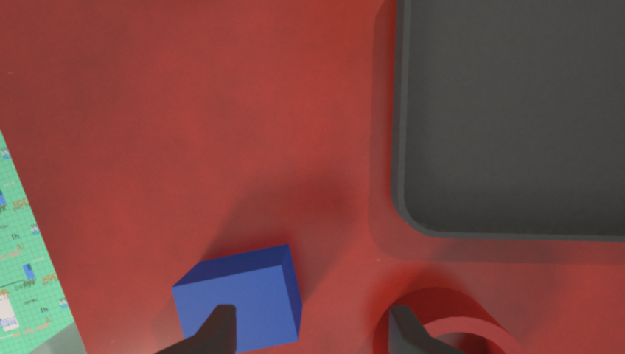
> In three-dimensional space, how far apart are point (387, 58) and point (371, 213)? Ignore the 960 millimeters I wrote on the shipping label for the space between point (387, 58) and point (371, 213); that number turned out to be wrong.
The distance is about 114 millimeters.
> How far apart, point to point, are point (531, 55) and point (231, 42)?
Approximately 215 millimeters.
